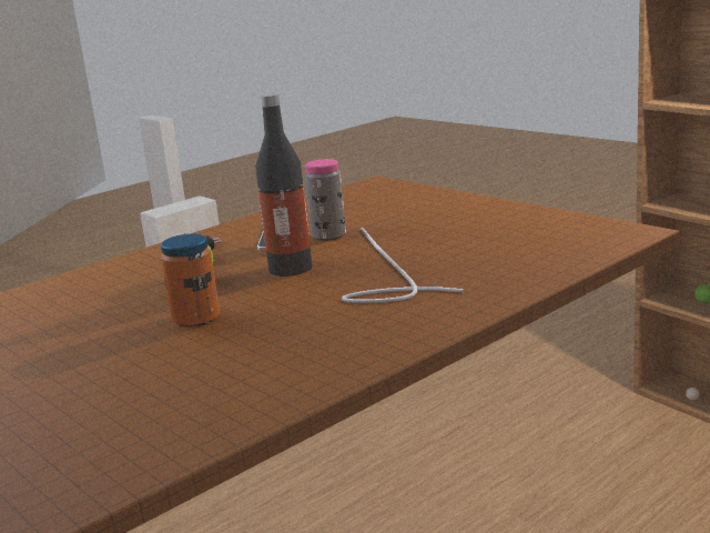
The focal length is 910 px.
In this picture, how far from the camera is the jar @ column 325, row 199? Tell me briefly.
Around 1.67 meters.
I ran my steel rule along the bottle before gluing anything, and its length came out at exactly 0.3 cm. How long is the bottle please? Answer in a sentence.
0.3 cm can't be right. It looks like about 0.3 meters.
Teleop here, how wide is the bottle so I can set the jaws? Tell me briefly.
Around 0.07 meters across.
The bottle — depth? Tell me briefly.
About 1.5 meters from the camera.
